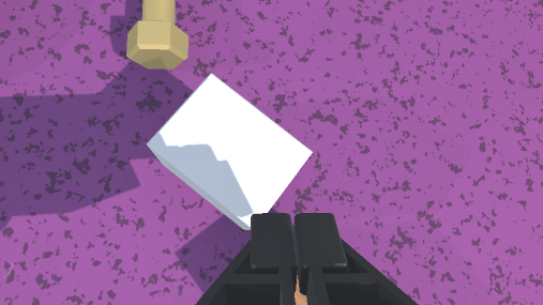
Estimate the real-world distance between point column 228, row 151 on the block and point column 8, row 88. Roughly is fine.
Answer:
Roughly 0.12 m.
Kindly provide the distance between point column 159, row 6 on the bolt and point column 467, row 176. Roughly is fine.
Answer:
Roughly 0.18 m.
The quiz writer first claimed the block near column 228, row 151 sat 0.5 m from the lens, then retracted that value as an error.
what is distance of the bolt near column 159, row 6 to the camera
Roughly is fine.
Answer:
Roughly 0.17 m.
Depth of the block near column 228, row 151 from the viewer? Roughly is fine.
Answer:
Roughly 0.14 m.
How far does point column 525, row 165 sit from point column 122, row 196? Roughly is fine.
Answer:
Roughly 0.21 m.
